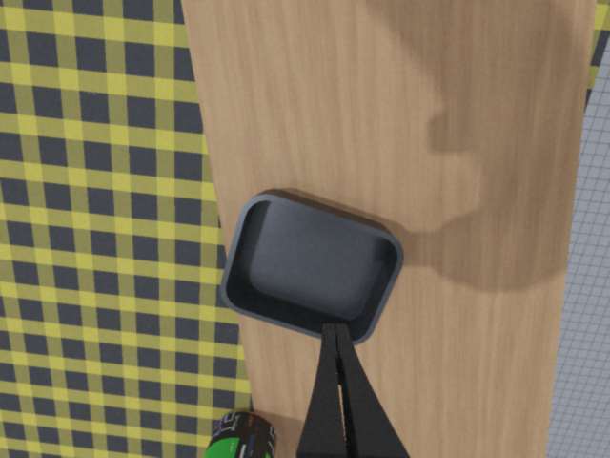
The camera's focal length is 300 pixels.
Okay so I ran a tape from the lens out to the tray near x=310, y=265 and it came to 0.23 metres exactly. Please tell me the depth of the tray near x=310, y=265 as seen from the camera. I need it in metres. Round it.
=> 0.23 metres
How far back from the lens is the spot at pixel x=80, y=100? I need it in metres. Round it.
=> Approximately 0.21 metres
